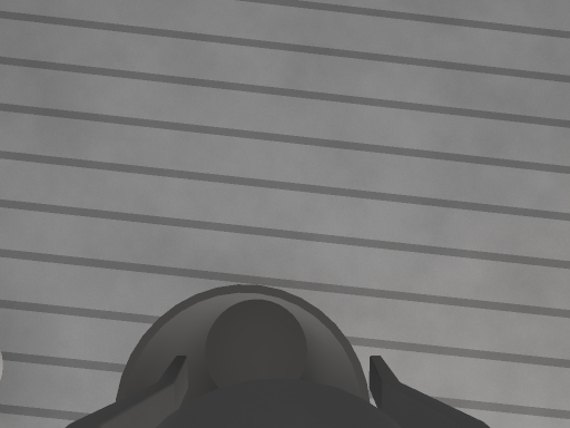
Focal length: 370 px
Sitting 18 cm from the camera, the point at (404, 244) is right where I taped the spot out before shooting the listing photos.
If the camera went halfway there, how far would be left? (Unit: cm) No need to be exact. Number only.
9

